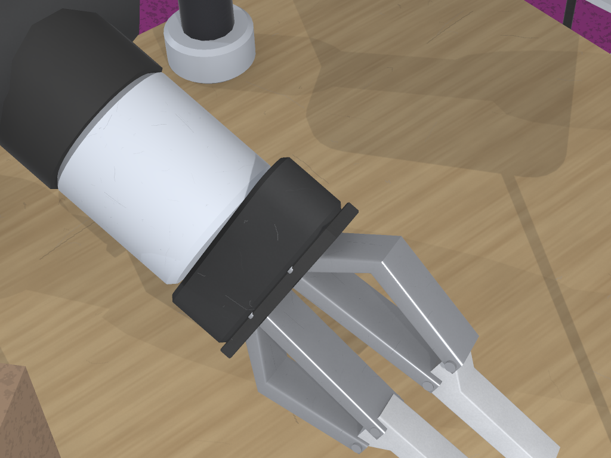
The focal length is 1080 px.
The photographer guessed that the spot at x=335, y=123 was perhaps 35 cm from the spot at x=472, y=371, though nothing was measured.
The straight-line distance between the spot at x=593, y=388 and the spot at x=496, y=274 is 10.6 cm.
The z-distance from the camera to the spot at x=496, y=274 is 73.8 cm.
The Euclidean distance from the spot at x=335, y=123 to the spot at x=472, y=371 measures 43 cm.
